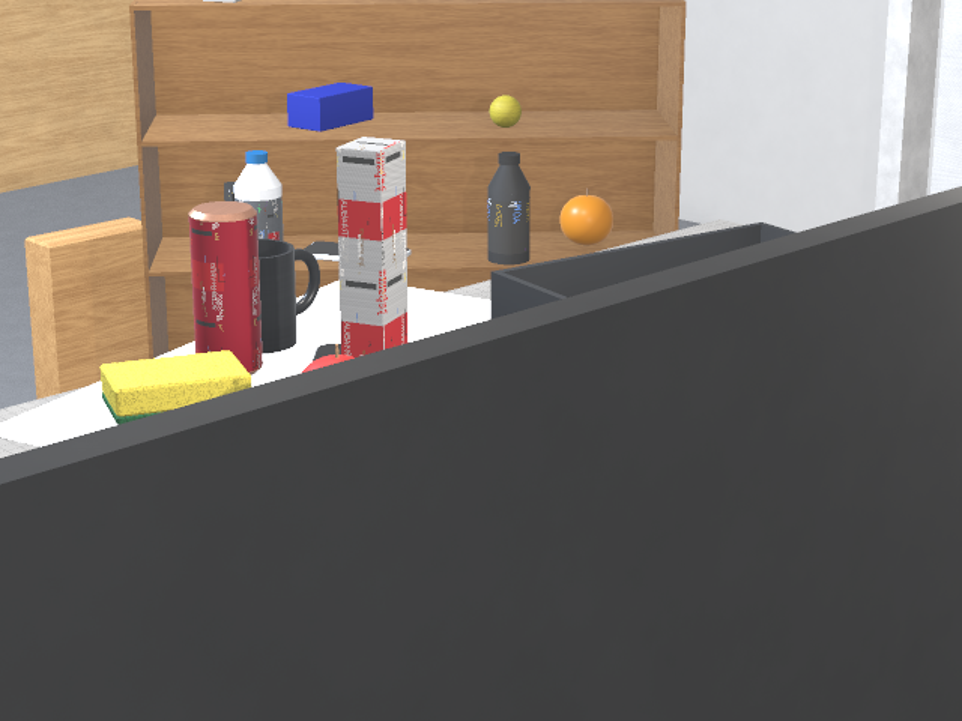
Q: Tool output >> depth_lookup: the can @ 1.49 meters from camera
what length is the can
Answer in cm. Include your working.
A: Depth ≈ 149.0 cm (your figure)
Endpoints: (222, 201), (228, 348)
Apparent size = √((228 − 222)² + (348 − 201)²) = 147 px
Focal length ≈ 1900 px
Physical size = depth × apparent size ÷ focal length = 149.0 × 147 ÷ 1900 = 11.5 cm
